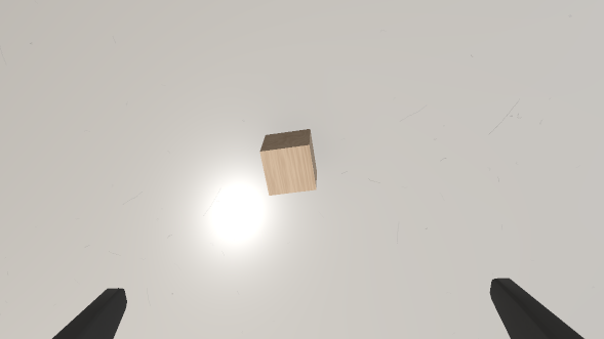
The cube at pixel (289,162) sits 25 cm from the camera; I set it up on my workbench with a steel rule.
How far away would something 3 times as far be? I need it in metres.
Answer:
0.75 m
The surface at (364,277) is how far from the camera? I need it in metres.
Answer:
0.315 m
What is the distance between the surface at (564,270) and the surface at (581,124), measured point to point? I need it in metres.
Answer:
0.109 m
